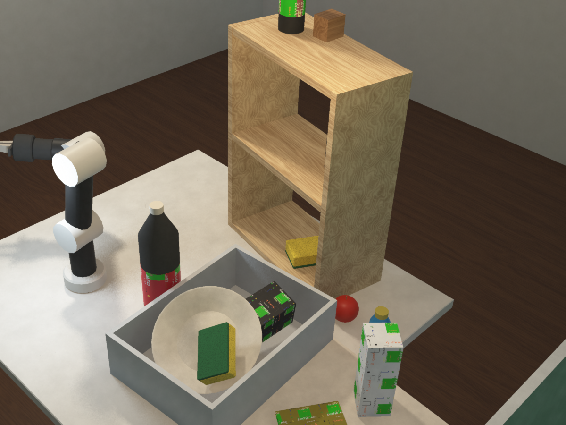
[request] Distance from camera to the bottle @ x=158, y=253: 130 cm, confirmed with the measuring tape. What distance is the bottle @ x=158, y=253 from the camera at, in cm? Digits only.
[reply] 130
